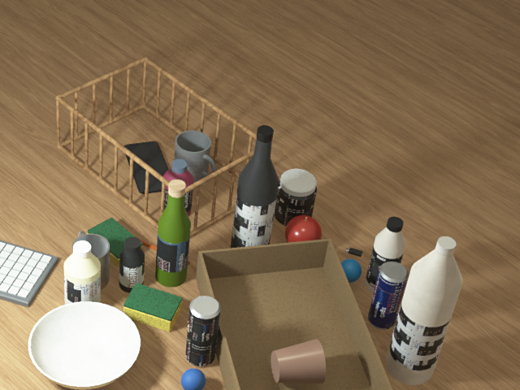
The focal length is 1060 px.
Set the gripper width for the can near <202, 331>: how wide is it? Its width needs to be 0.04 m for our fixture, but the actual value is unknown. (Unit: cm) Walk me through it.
Distance from the camera: about 182.3 cm
Edges: (188, 329), (217, 332)
Apparent size = sqrt((217 - 188)^2 + (332 - 329)^2) = 29 px
Physical size = distance from the camera * apparent size / focal length = 182.3 * 29 / 1060 = 5.0 cm
